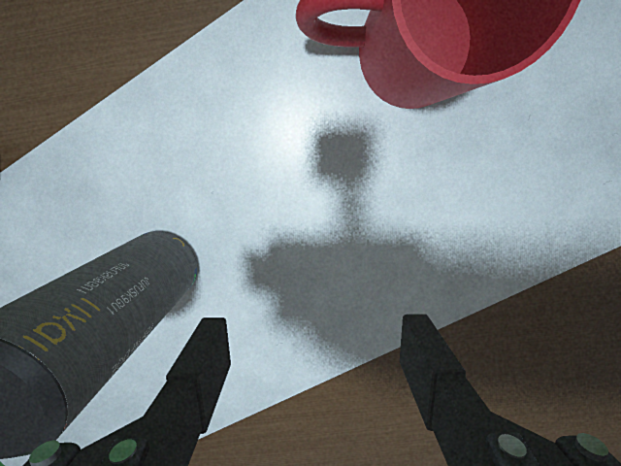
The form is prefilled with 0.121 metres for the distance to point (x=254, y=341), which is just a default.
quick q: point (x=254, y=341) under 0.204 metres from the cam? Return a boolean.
False
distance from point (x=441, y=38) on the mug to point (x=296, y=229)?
0.151 metres
